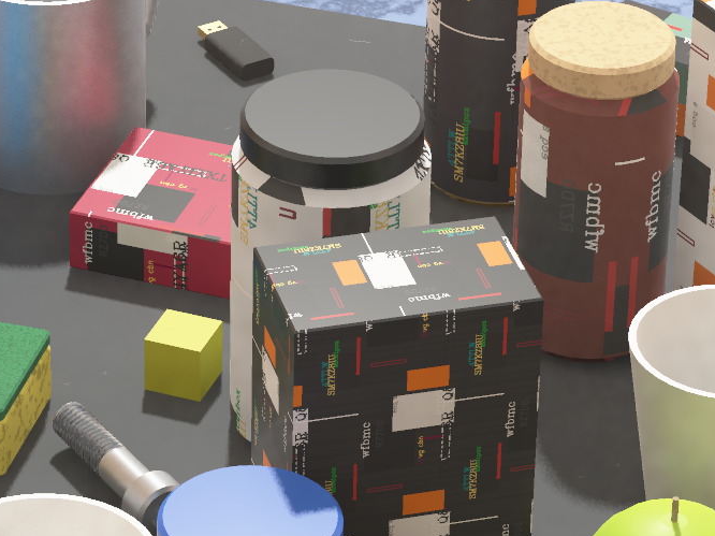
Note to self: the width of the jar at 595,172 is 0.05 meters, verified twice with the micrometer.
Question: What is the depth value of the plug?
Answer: About 1.54 meters.

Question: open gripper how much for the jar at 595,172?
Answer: 0.05 meters.

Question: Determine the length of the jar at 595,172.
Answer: About 0.12 meters.

